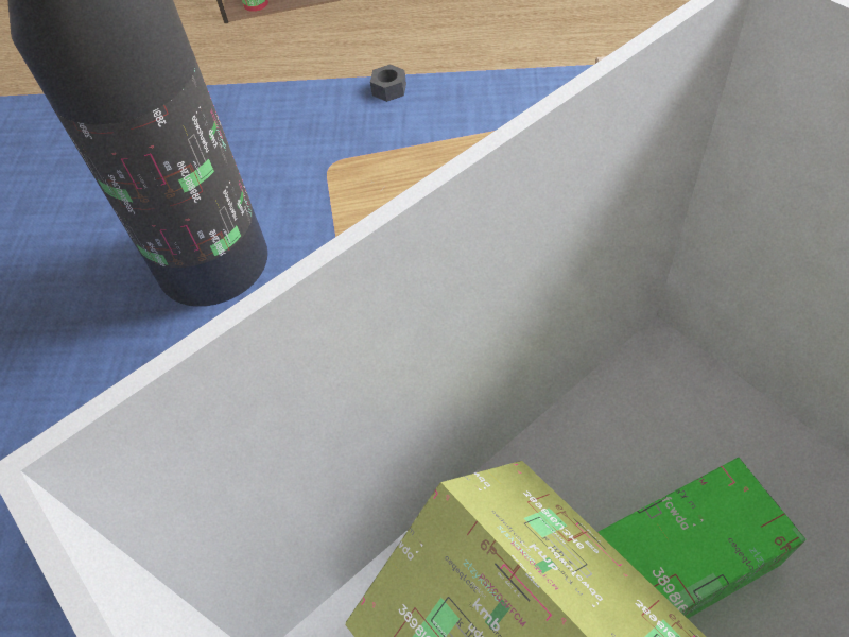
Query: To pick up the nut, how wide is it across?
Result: Around 27 mm
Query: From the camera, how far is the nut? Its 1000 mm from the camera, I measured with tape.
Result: 1000 mm
